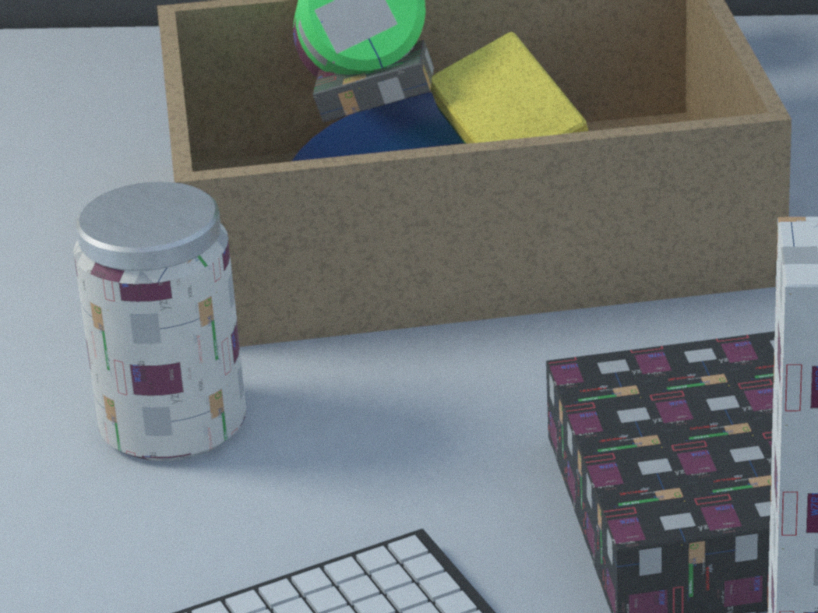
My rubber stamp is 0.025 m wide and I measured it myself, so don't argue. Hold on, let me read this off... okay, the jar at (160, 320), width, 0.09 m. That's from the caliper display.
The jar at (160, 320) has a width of 0.09 m.
